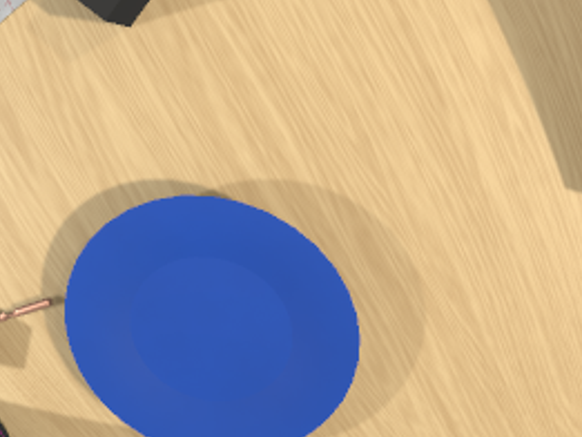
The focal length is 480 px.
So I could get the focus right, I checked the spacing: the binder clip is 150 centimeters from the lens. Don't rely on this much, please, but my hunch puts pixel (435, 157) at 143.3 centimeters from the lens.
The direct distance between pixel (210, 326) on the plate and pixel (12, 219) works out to 13.9 centimeters.
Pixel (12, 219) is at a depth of 26.5 centimeters.
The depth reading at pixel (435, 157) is 25 centimeters.
